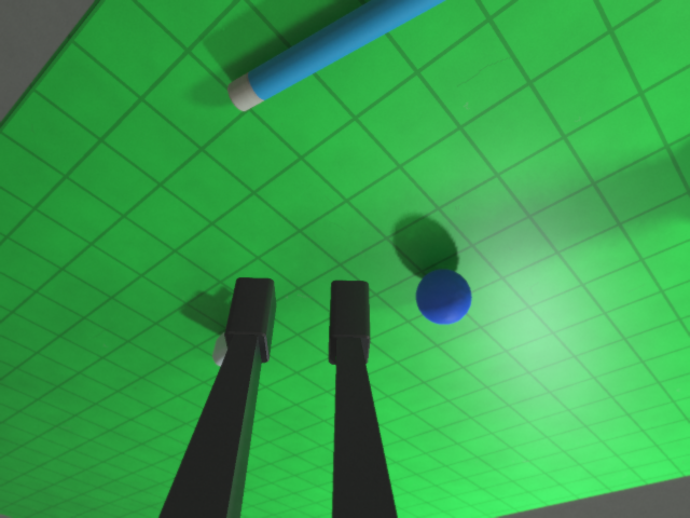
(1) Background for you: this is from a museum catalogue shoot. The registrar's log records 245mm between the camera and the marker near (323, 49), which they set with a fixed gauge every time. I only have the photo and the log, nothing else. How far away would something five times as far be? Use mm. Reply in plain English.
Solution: It works out to 1225mm.
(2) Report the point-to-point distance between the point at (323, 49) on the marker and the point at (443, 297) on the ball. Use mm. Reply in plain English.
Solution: Straight line: 176mm.
